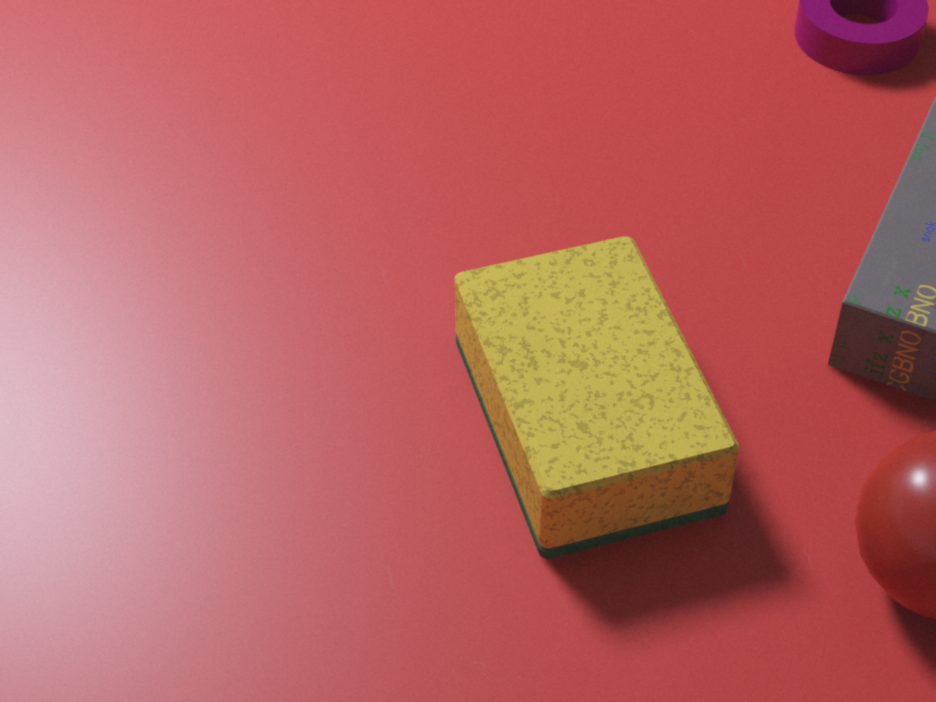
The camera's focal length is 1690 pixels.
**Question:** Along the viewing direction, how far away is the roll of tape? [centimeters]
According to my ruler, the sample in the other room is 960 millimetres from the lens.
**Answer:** around 78.2 cm

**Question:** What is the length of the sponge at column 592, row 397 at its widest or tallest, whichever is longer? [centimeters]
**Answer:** around 11.8 cm

